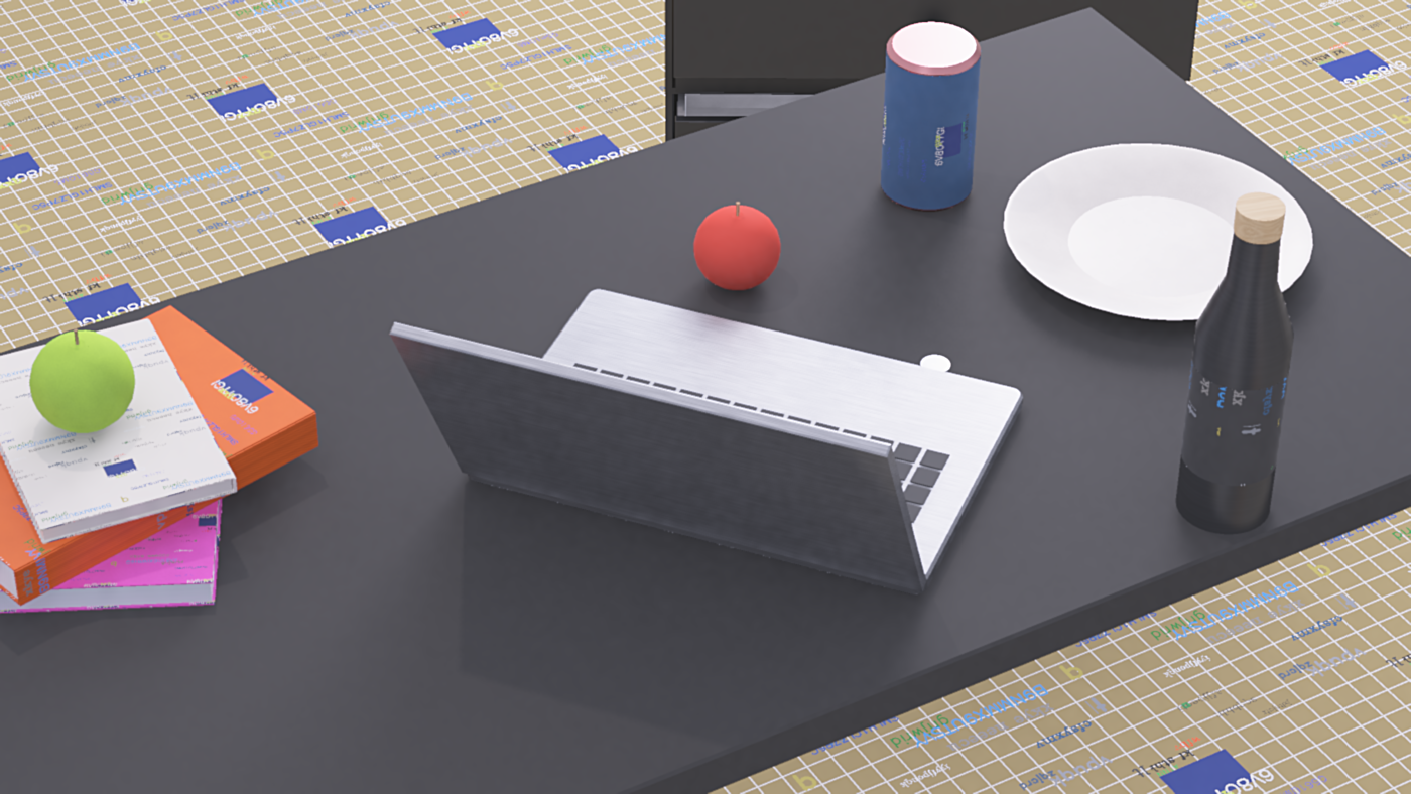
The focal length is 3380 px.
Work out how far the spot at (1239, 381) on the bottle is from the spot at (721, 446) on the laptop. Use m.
0.33
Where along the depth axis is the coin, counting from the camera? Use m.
2.28
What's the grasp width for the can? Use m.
0.06
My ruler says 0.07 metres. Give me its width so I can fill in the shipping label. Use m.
0.07
